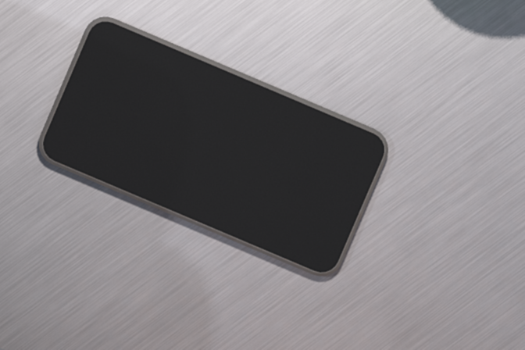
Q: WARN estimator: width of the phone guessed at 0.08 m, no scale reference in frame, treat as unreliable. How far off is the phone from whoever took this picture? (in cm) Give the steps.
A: True span: about 7.7 cm
Opposite edges: (182, 218), (244, 73)
Span in pixels = sqrt((244 - 182)^2 + (218 - 73)^2) = 158 px
Focal length: about 3980 px
Distance from the camera = focal length * true span / span in pixels = 3980 * 7.7 / 158 = 194.0 cm
